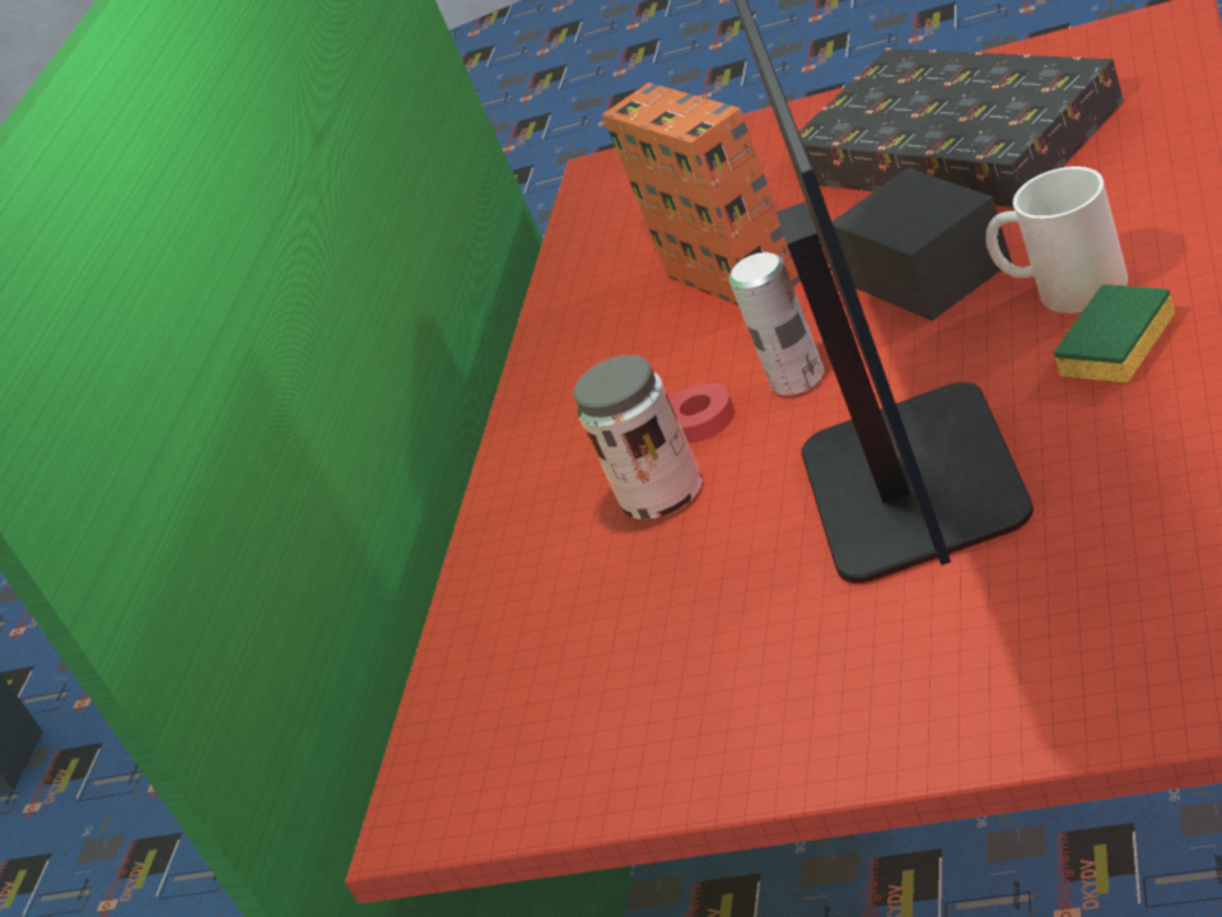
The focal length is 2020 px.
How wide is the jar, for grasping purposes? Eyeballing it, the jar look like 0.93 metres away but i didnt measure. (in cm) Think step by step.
Distance ≈ 180.0 cm
Endpoints: (597, 455), (677, 419)
Size in pixels = √((677 − 597)² + (455 − 419)²) = 88 px
True size = distance × size in pixels / focal length = 180.0 × 88 / 2020 = 7.8 cm
